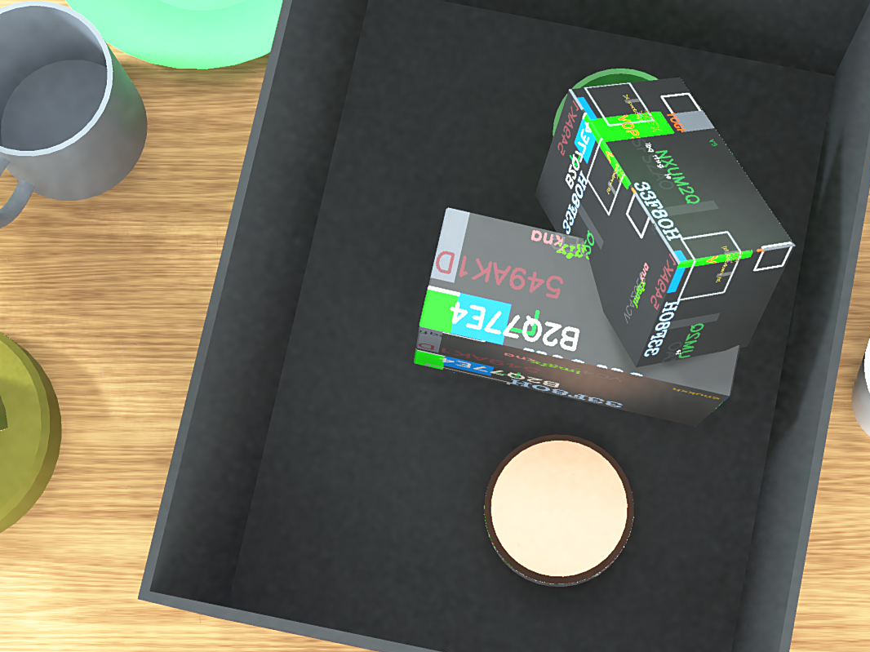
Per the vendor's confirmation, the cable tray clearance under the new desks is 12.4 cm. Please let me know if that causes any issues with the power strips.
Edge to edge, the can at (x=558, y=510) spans 8.4 cm.
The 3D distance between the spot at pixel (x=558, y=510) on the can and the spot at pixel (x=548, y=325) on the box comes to 14.8 cm.
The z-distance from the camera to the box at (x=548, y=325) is 93.7 cm.
